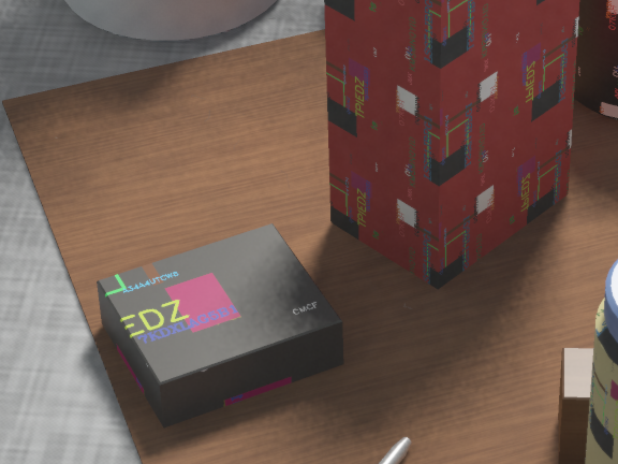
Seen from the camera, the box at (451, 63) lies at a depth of 97 cm.
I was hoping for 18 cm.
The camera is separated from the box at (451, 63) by 97 cm.
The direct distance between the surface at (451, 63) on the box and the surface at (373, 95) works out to 5 cm.
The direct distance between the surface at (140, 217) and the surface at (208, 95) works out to 10 cm.
